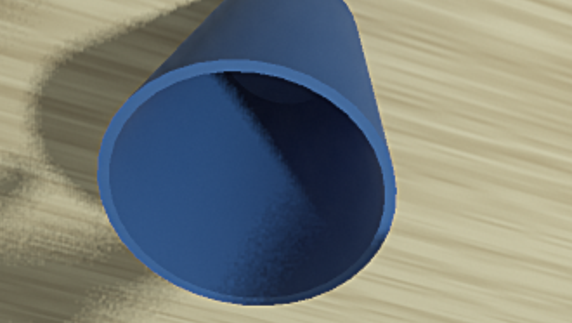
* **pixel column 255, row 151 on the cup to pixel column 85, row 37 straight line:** 3.2 inches.
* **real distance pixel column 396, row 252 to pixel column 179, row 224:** 5.2 inches.
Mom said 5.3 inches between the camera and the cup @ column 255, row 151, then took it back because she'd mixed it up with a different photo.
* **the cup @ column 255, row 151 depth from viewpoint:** 10.3 inches.
